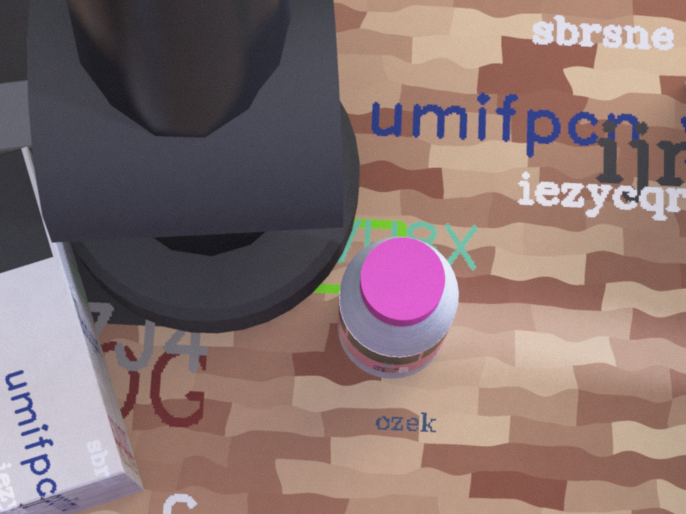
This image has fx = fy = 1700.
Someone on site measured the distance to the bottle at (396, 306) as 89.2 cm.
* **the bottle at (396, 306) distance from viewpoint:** 89.2 cm.
